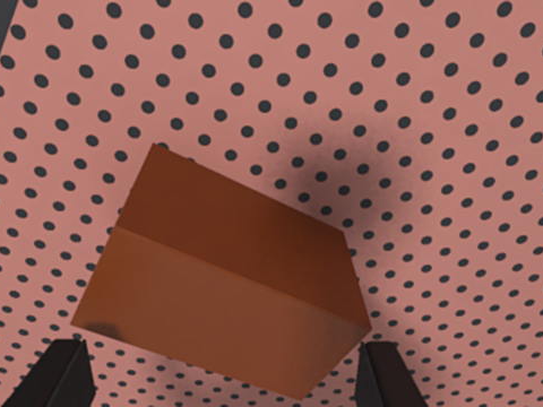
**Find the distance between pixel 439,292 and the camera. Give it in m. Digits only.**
0.21

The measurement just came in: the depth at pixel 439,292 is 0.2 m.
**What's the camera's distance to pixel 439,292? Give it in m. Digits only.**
0.2

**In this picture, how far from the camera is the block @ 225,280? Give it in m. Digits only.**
0.12

